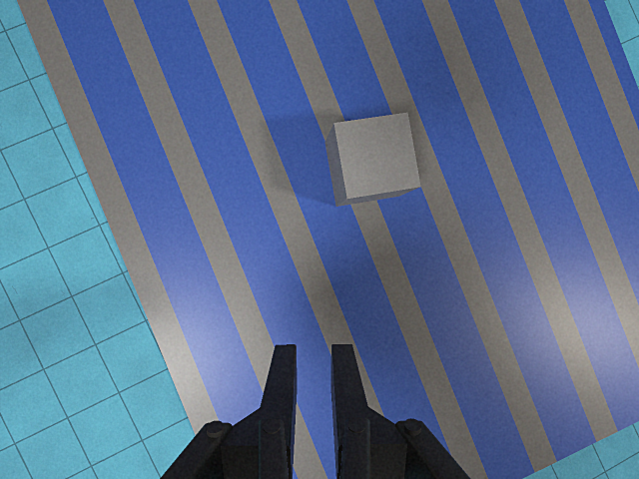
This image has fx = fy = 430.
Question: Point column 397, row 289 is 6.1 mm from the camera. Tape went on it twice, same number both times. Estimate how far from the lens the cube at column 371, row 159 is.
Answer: 208 mm

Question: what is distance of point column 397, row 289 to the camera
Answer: I think there's been a mix-up: it looks like 246 mm, not 6.1 mm.

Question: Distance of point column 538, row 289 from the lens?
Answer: 255 mm

